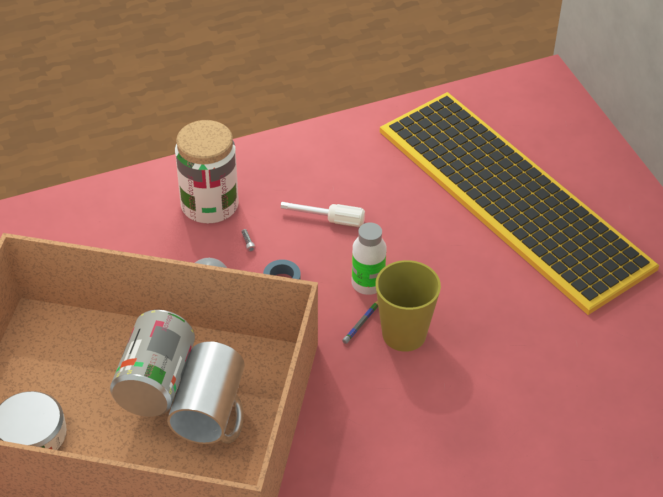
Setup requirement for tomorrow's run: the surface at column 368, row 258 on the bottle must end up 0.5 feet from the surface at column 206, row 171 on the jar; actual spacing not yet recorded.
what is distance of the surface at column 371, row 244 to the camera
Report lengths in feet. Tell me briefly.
Roughly 5.7 feet.
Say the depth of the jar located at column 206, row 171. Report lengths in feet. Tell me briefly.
Depth: 5.9 feet.
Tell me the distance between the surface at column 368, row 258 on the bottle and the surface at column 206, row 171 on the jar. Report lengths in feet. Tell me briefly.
About 0.8 feet.
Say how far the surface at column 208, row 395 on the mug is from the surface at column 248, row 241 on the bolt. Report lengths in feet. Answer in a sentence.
My estimate is 1.1 feet.
